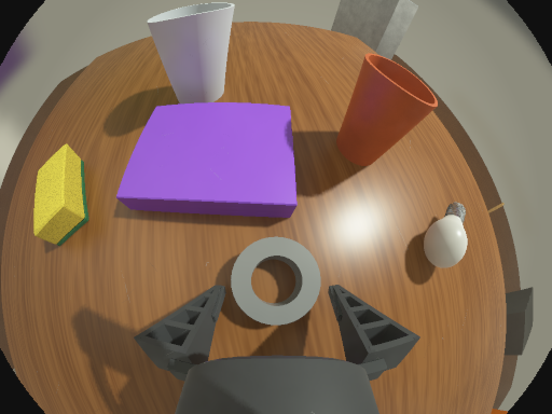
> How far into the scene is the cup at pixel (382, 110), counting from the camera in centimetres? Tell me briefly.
I'd say 11.4 cm.
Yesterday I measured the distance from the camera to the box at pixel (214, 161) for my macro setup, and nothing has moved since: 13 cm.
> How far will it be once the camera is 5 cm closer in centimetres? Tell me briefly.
That comes to 8 cm.
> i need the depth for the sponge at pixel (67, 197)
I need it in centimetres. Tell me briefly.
The depth is 9.4 cm.
